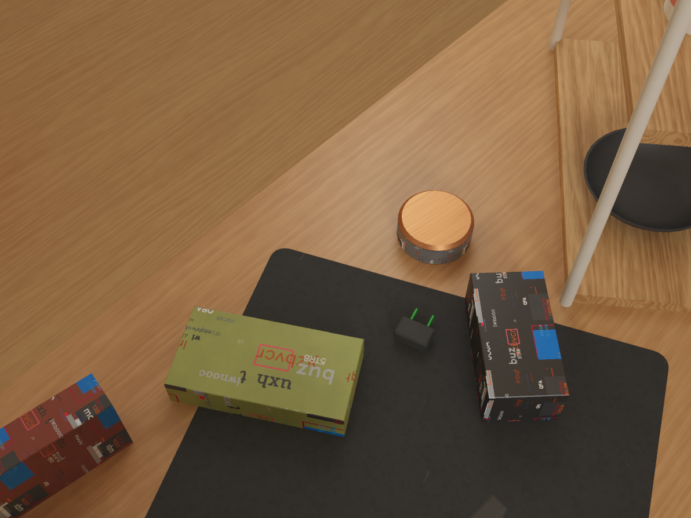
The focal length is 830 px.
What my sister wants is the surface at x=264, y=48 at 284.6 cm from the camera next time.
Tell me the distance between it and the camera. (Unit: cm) Along the camera's viewing axis, the surface at x=264, y=48 is 252.4 cm out.
